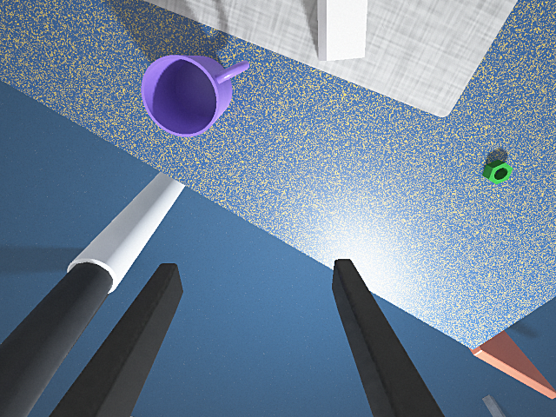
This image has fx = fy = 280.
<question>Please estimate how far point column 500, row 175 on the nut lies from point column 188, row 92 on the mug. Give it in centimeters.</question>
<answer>~50.6 centimeters</answer>
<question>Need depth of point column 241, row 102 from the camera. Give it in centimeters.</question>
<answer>~40.8 centimeters</answer>
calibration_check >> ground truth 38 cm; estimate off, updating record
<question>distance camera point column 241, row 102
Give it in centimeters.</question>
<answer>38 centimeters</answer>
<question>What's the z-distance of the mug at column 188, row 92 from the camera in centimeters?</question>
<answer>~36.9 centimeters</answer>
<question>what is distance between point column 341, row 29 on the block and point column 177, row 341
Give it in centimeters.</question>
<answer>~206.4 centimeters</answer>
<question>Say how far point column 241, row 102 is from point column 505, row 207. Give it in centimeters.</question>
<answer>~45.3 centimeters</answer>
